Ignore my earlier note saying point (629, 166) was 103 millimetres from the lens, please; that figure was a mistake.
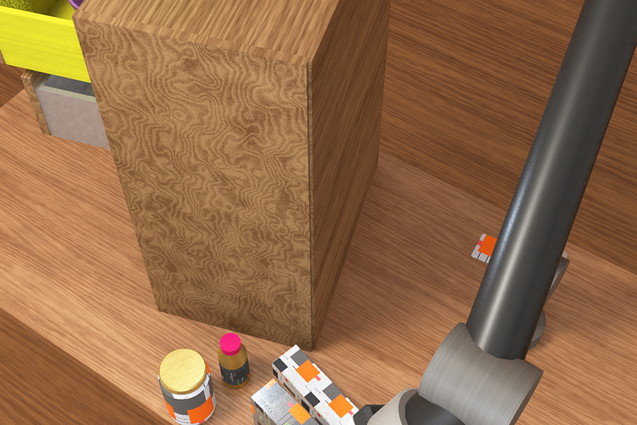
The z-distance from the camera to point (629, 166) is 2672 millimetres.
